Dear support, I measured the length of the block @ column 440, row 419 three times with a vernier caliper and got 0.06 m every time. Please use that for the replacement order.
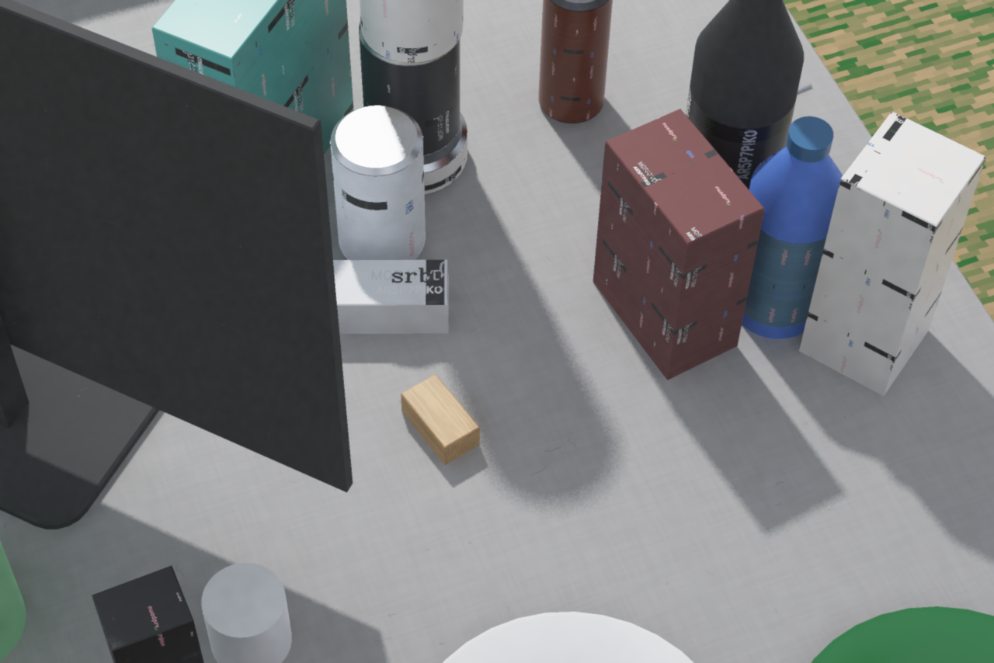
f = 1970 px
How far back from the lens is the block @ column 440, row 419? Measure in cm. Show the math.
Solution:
Real size = 6.0 cm (given)
Opposite edges: (414, 386), (467, 452)
Size in the image = √((467 − 414)² + (452 − 386)²) = 85 px
Distance from the camera = focal length × real size ÷ size in the image = 1970 × 6.0 ÷ 85 = 139.1 cm
